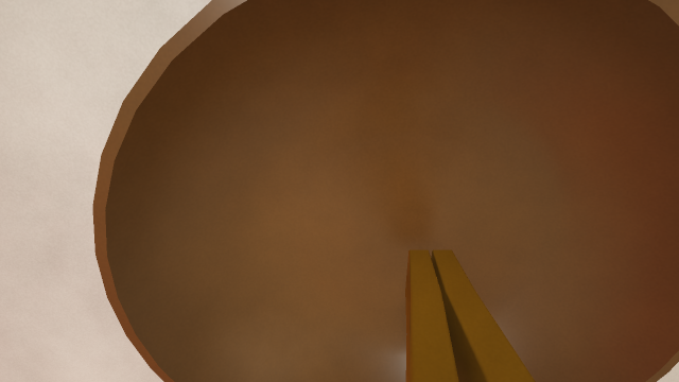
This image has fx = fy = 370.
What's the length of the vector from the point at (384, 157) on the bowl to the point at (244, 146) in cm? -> 4.3 cm
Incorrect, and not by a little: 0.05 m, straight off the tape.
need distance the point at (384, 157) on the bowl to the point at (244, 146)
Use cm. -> 5 cm
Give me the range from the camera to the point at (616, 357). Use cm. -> 14 cm
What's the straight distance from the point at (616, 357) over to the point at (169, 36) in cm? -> 19.9 cm
